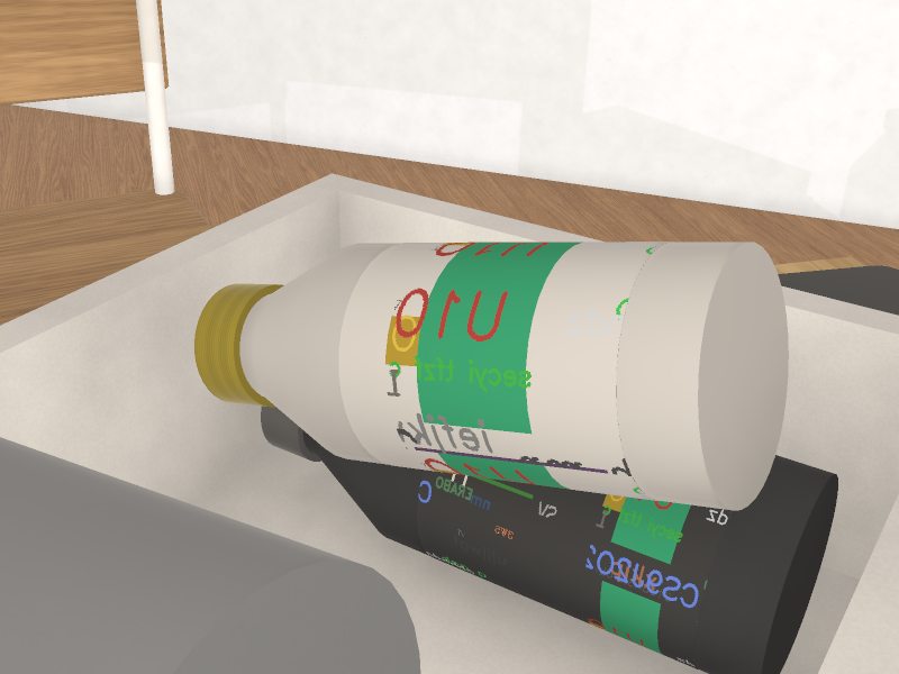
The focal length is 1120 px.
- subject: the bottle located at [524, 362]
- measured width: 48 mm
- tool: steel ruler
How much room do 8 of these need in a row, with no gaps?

It works out to 384 mm.

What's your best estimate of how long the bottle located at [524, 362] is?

It's 136 mm long.

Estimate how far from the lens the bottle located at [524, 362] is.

208 mm.

